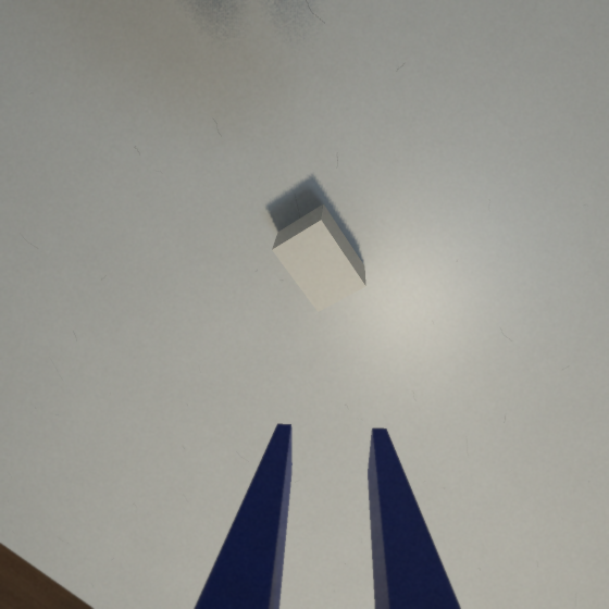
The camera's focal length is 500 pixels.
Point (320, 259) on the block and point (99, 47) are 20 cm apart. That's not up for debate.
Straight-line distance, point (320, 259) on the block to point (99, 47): 20 cm.
